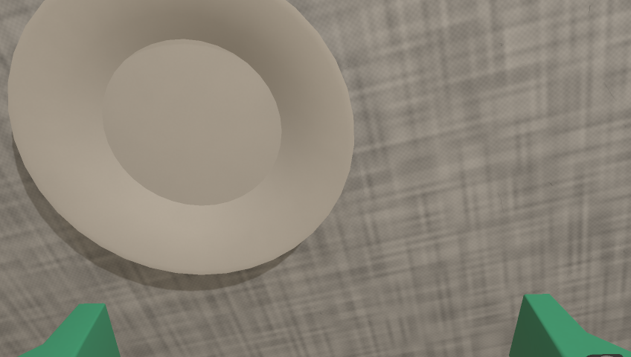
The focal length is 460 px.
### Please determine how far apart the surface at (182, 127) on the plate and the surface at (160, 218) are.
~4.7 cm.

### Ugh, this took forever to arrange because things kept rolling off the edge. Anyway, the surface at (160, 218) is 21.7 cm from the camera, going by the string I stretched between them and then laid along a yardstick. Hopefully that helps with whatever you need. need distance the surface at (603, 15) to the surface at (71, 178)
~23.6 cm.

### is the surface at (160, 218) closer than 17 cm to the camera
Nope.

